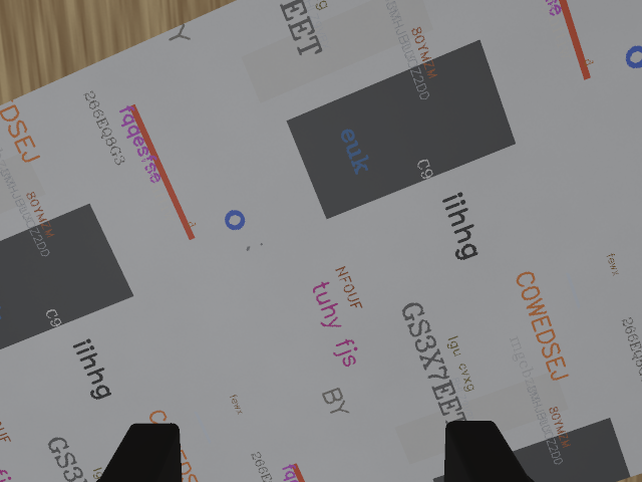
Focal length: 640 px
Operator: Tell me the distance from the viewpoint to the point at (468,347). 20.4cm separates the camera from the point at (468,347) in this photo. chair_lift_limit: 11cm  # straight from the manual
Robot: Using the given value, 20.4cm.
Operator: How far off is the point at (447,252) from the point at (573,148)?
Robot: 4.8cm
